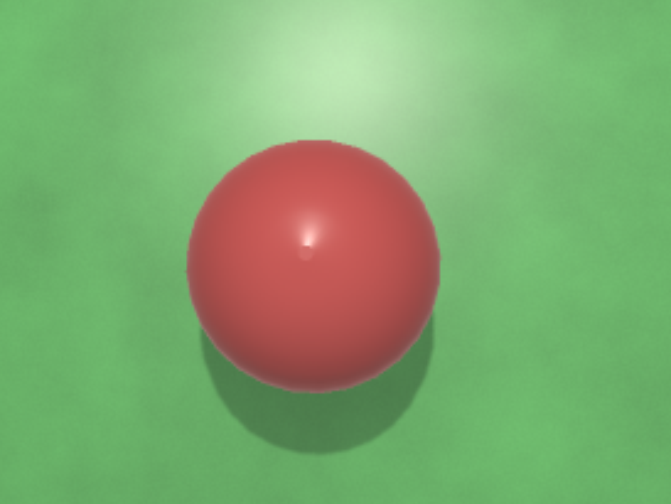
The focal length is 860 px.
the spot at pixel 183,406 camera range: 26 centimetres.
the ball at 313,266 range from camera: 20 centimetres.
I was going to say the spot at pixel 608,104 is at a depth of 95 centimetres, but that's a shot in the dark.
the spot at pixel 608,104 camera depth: 27 centimetres.
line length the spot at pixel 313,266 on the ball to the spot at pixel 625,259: 11 centimetres.
